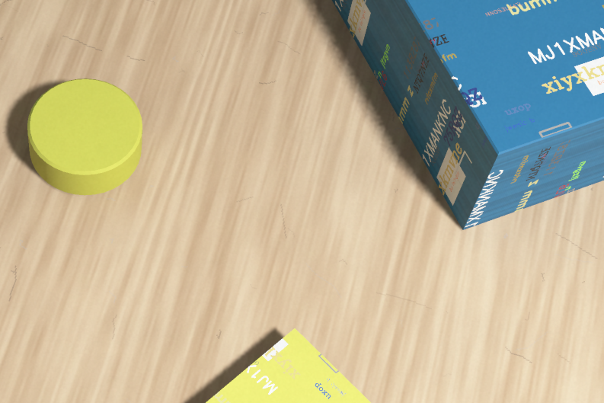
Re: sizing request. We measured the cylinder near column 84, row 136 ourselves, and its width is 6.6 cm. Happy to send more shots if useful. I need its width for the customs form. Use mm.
66 mm
